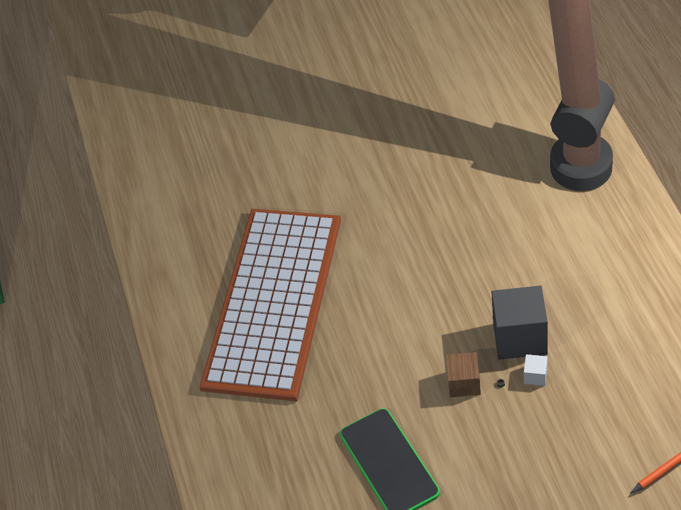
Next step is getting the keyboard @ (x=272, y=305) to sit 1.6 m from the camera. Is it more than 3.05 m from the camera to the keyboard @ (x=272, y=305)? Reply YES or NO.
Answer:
NO
